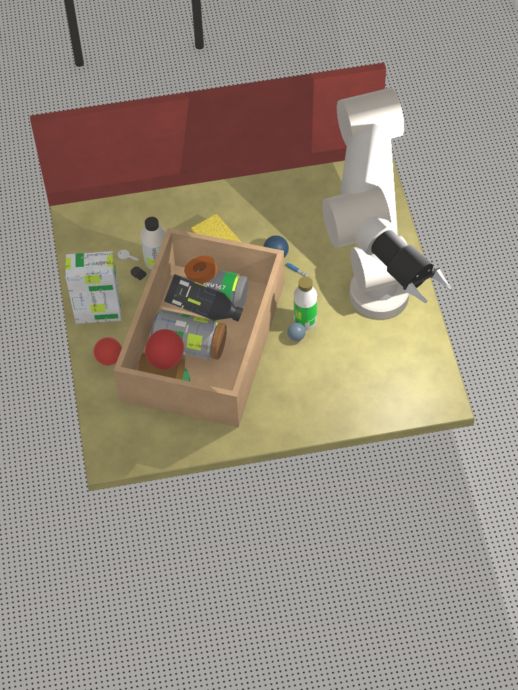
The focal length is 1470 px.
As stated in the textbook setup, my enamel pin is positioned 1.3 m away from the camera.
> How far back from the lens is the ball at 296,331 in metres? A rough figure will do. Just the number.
3.1
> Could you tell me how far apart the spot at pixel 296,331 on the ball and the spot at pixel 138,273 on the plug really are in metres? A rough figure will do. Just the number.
0.4
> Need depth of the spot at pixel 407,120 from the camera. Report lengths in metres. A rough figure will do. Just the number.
4.4
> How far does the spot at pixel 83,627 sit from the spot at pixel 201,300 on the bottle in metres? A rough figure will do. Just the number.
1
